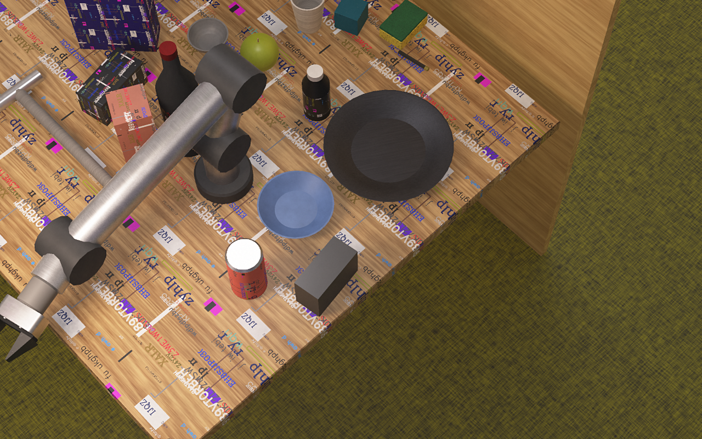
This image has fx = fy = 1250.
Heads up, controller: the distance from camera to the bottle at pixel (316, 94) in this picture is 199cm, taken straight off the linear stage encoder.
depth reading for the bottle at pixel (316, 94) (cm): 199
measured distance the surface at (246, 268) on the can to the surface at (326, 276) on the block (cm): 12
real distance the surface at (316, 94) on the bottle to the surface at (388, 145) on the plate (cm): 15
